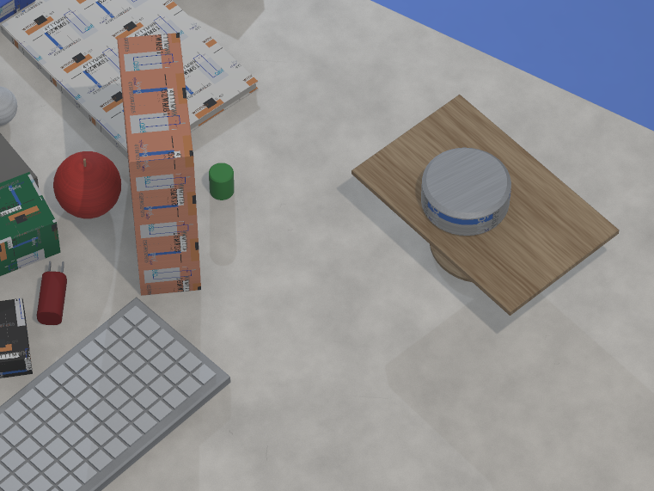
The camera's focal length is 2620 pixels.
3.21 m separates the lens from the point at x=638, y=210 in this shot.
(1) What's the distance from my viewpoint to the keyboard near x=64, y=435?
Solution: Depth: 2.99 m.
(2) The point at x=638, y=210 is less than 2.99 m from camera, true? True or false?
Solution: False
